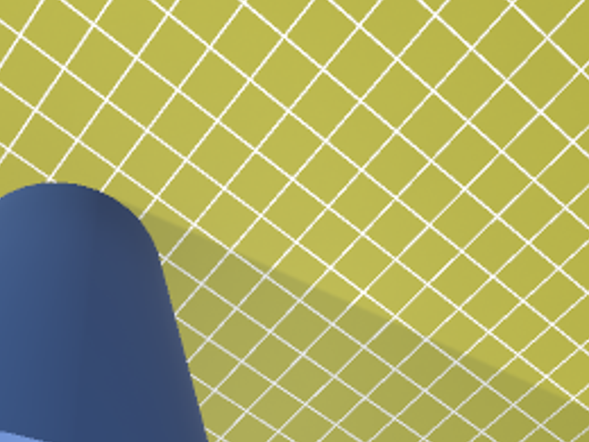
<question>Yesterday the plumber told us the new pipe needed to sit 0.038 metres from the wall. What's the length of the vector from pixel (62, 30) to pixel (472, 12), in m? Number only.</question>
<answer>0.08</answer>
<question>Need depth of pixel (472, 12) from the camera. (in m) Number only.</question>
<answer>0.167</answer>
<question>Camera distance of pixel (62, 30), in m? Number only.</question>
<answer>0.154</answer>
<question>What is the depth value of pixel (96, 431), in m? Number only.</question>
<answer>0.076</answer>
